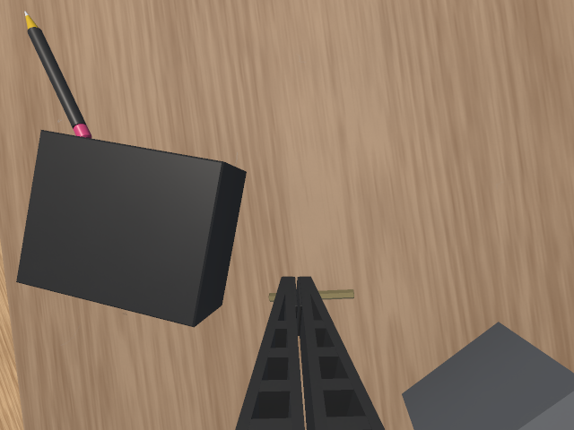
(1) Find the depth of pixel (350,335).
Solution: 7.1 inches
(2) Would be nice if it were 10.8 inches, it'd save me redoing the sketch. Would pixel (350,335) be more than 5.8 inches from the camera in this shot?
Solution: yes
